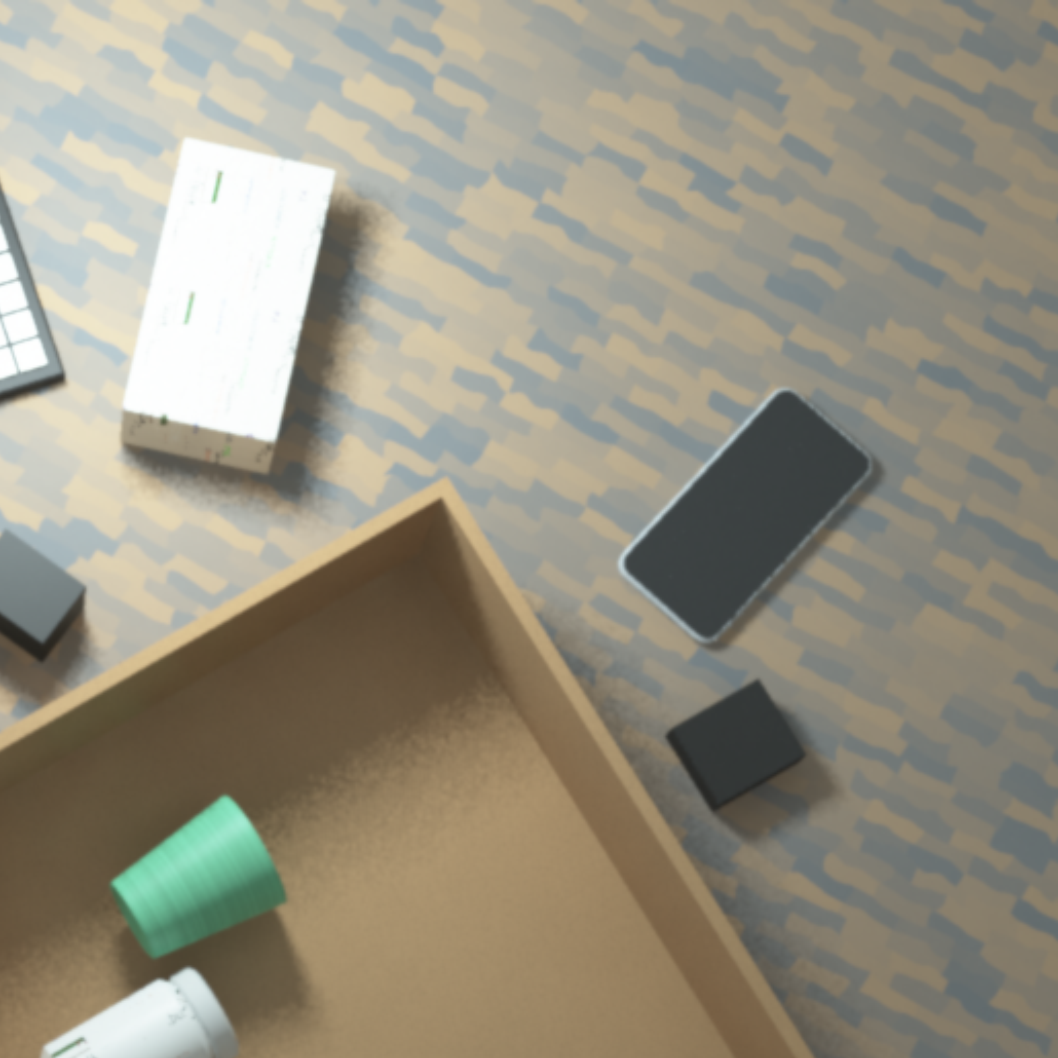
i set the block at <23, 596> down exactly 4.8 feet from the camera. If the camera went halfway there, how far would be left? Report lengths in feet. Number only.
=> 2.4
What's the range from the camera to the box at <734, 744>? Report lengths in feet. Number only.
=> 4.8
